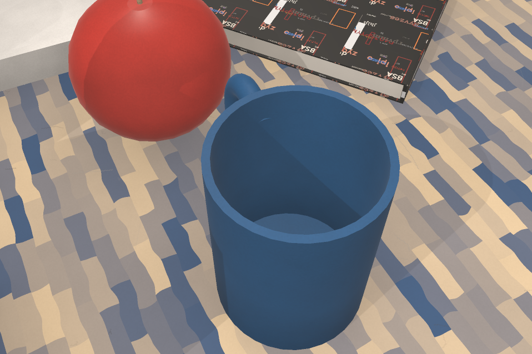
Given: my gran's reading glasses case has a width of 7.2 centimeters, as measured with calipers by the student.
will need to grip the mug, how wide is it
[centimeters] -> Approx. 6.2 centimeters.
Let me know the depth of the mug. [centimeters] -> Approx. 26 centimeters.
